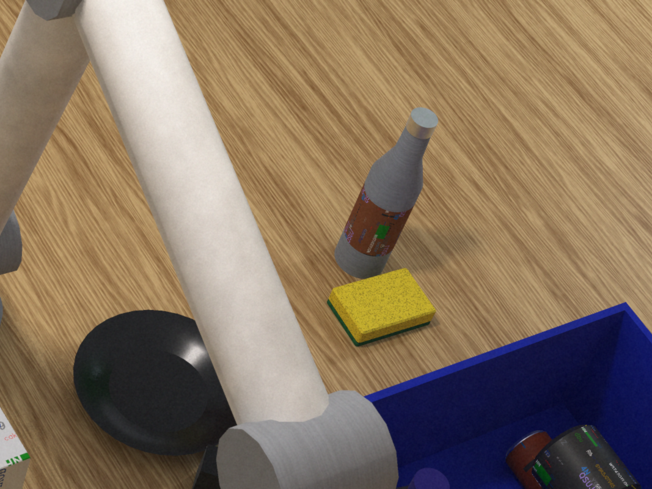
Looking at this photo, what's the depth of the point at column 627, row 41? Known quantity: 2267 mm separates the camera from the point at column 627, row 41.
2267 mm from the camera.
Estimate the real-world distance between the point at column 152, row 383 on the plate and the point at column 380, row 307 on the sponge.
277 mm
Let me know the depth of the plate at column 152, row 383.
The depth is 1643 mm.
